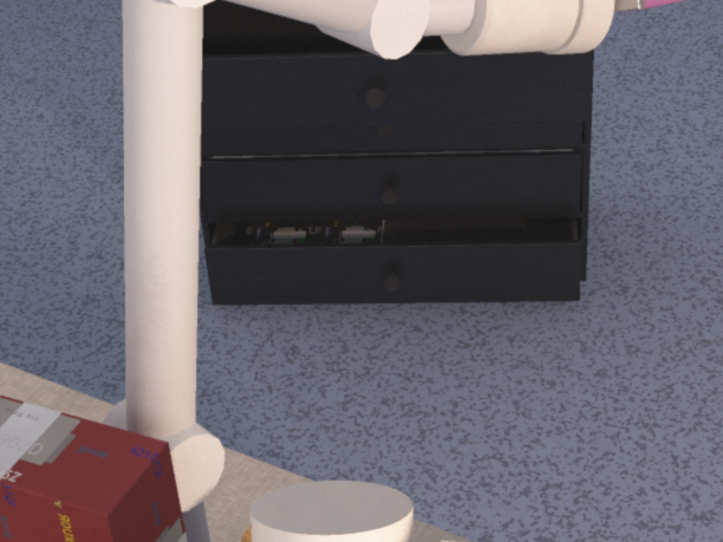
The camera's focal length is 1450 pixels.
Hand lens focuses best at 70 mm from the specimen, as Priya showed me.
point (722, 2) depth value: 3243 mm
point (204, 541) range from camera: 904 mm
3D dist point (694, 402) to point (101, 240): 1096 mm
